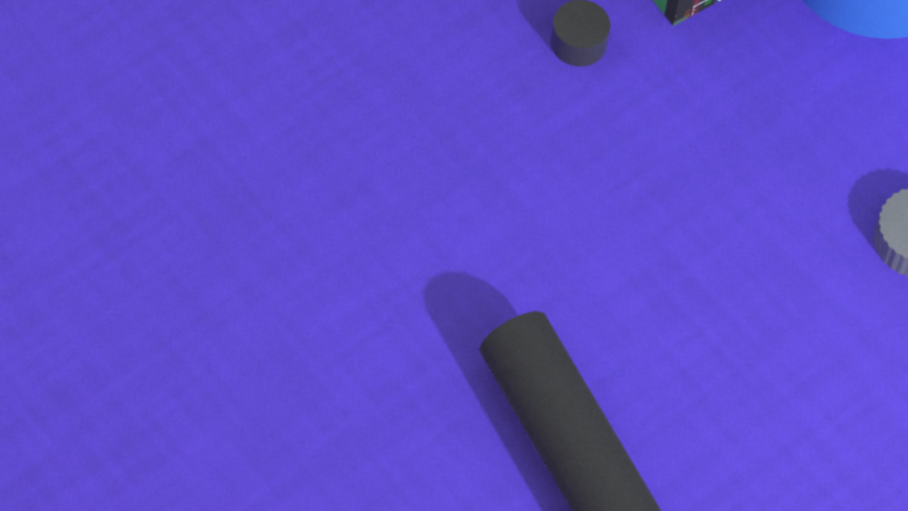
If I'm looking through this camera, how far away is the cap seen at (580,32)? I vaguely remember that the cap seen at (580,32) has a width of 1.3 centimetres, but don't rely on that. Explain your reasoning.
Actual size ≈ 2.0 cm
Edge pixels: (552, 28), (608, 37)
Size in pixels = √((608 − 552)² + (37 − 28)²) = 57 px
Focal length ≈ 3410 px
Distance = focal length × actual size / size in pixels = 3410 × 2.0 / 57 = 119.6 cm
